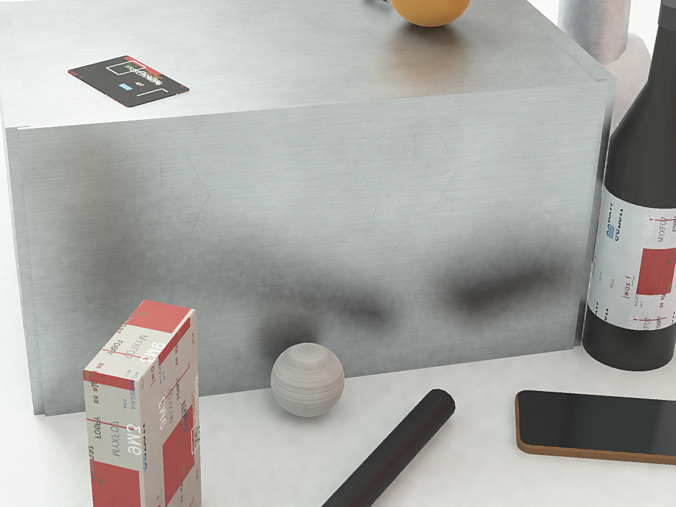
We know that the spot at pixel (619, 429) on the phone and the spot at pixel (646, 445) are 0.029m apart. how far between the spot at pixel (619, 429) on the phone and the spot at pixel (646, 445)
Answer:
0.029m.
